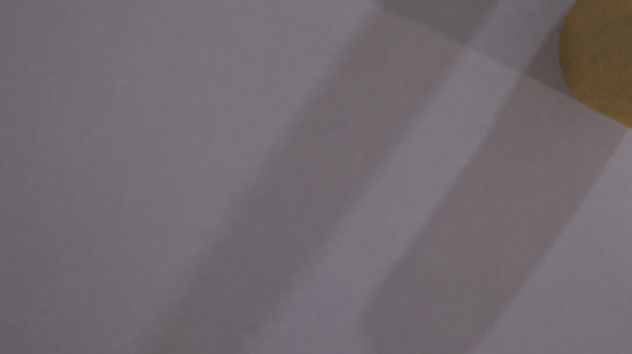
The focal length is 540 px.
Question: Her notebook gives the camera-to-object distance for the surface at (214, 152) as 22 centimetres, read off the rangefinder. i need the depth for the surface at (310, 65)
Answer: Approximately 21 centimetres.

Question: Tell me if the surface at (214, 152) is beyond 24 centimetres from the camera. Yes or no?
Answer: No.

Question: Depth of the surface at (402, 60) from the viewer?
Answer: Approximately 21 centimetres.

